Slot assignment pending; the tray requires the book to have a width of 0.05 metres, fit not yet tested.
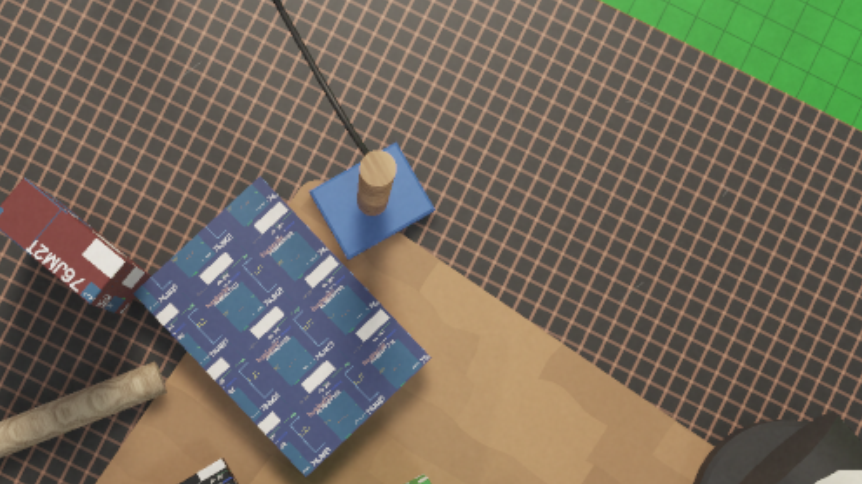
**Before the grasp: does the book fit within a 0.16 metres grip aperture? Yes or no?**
yes

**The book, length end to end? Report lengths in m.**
~0.18 metres

